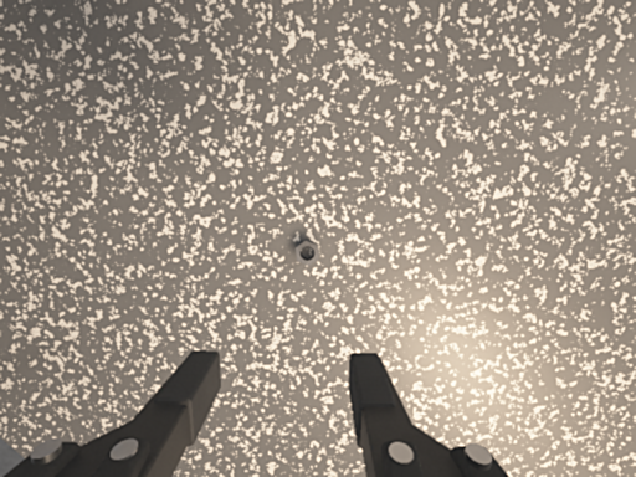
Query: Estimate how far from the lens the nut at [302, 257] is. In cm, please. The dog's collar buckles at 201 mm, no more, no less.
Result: 21.3
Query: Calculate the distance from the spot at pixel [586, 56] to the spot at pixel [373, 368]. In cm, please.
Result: 24.4
